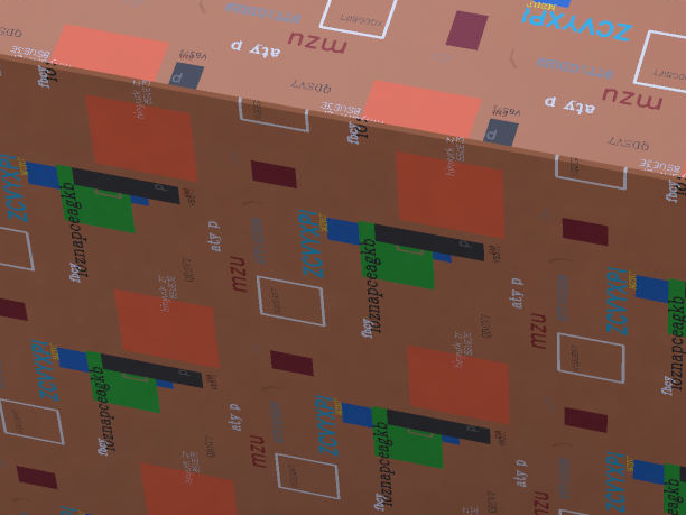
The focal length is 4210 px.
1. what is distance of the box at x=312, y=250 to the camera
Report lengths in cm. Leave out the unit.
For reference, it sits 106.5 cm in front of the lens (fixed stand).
106.5
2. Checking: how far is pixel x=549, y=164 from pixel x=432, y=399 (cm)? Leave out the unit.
11.2
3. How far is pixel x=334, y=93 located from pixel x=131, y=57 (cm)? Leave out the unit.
5.2
